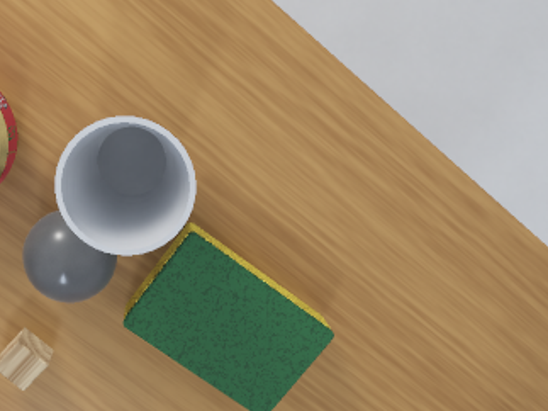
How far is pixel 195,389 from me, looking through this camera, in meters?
0.455

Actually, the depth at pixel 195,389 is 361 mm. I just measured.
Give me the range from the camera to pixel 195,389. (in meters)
0.361

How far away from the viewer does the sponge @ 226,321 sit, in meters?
0.33

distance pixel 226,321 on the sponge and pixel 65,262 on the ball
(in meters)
0.086

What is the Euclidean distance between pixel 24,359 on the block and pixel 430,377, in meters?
0.219

